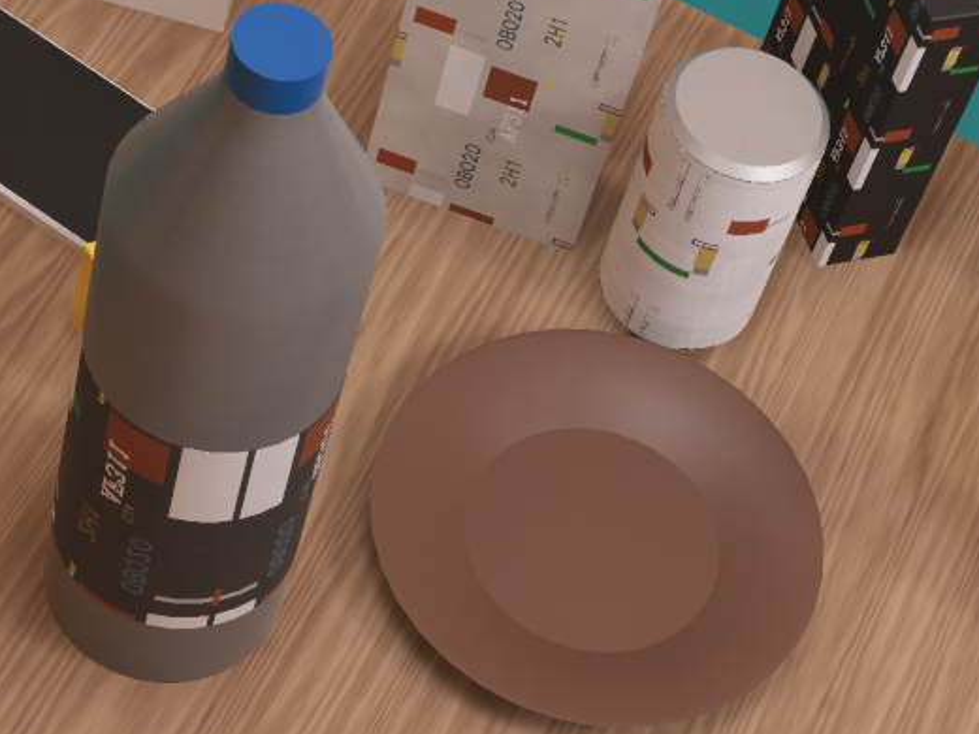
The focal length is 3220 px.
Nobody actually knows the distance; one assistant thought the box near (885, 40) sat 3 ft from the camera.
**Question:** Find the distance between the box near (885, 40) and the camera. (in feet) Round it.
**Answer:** 4 ft

